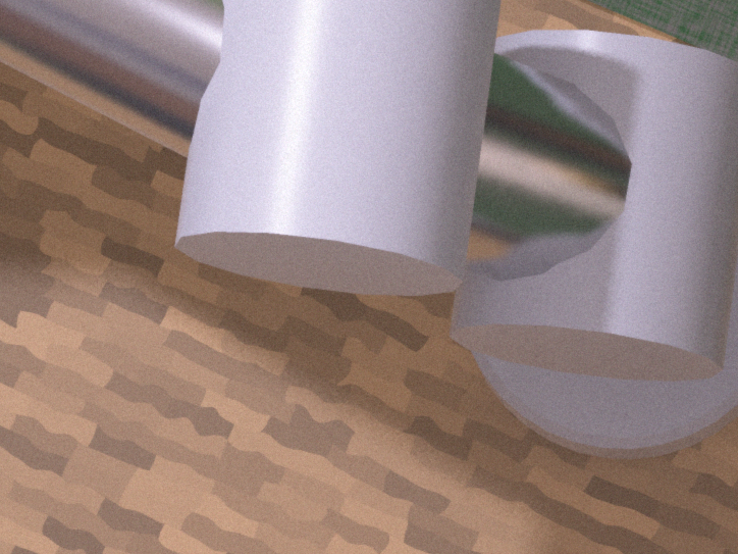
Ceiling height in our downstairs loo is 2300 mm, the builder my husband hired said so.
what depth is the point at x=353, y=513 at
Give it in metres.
approximately 2.1 m
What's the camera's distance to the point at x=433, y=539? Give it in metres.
approximately 2.09 m
